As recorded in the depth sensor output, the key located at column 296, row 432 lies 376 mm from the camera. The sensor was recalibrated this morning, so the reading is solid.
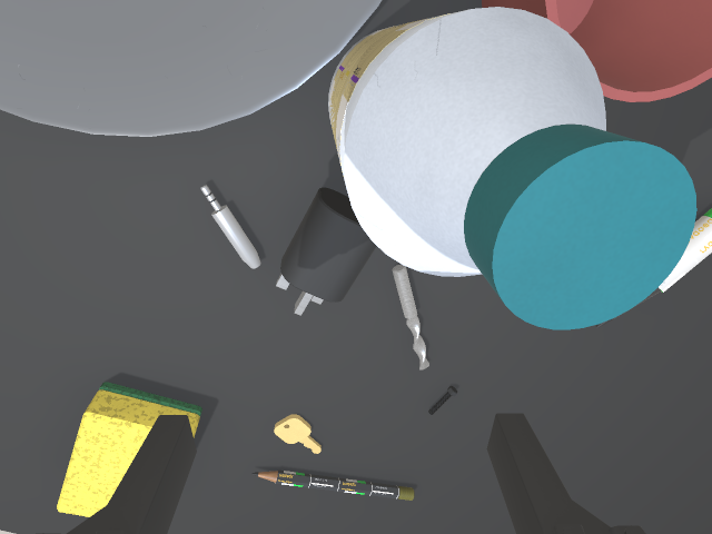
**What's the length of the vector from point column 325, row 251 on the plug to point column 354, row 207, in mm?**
About 118 mm

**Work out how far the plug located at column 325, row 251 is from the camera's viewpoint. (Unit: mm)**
About 249 mm

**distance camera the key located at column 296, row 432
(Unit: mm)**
376 mm

